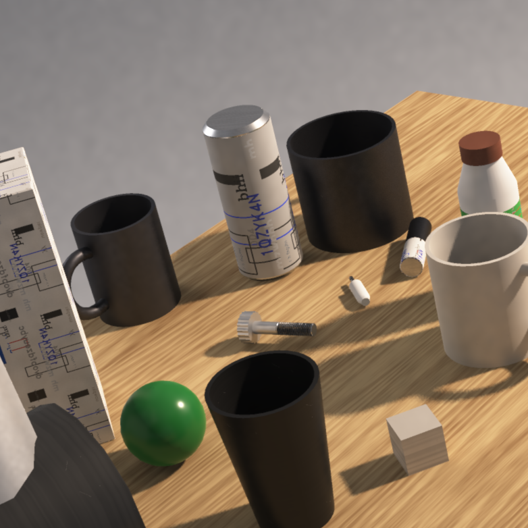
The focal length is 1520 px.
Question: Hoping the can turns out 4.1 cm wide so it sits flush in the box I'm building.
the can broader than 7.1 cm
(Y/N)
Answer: N.

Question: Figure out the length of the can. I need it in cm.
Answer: 14

